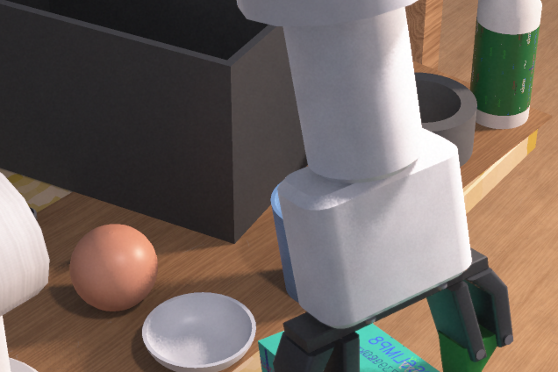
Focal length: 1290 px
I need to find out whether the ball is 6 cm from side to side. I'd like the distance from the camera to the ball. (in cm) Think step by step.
Real size ≈ 6.5 cm
Edges: (69, 267), (157, 267)
Size in pixels = 157 - 69 = 88 px
Depth = focal length * real size / size in pixels = 1290 * 6.5 / 88 = 95.3 cm
